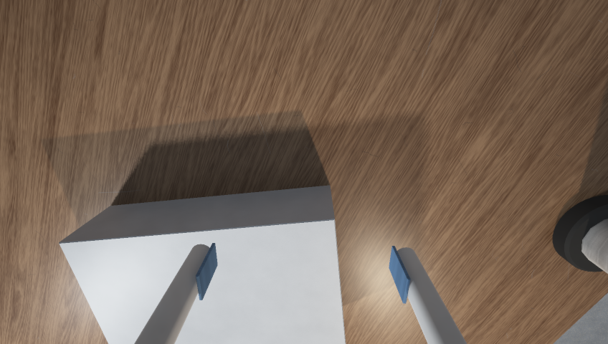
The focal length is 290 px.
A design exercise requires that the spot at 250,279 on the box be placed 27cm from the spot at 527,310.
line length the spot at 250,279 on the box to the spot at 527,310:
36.5cm
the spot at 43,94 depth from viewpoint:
29.4cm
